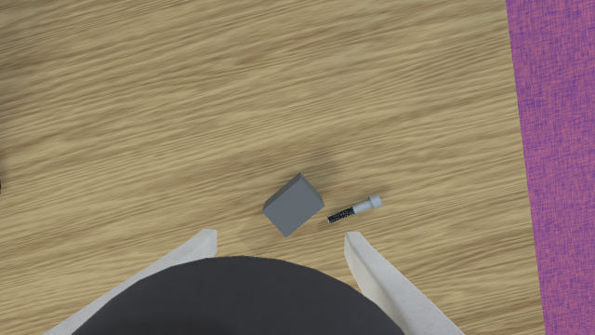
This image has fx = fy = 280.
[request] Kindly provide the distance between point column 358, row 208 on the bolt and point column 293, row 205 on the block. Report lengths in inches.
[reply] Straight-line distance, point column 358, row 208 on the bolt to point column 293, row 205 on the block: 2.3 inches.
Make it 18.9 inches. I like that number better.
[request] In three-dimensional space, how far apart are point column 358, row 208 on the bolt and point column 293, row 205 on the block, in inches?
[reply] The straight-line distance between point column 358, row 208 on the bolt and point column 293, row 205 on the block is 2.3 inches.
